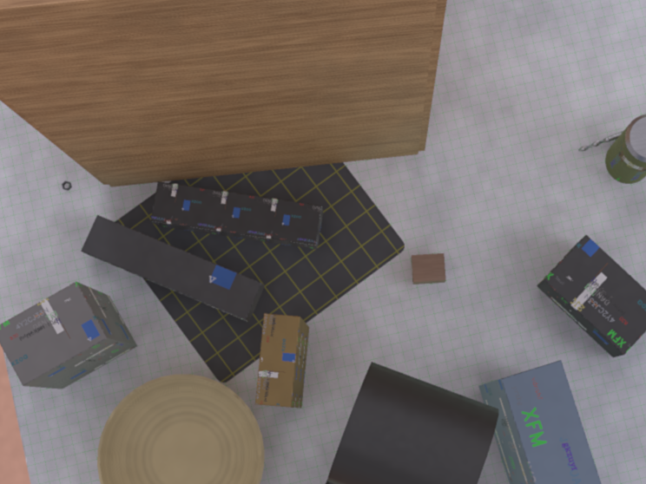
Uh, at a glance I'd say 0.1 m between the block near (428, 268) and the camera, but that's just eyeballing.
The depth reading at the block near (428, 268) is 1.43 m.
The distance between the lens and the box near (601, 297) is 1.38 m.
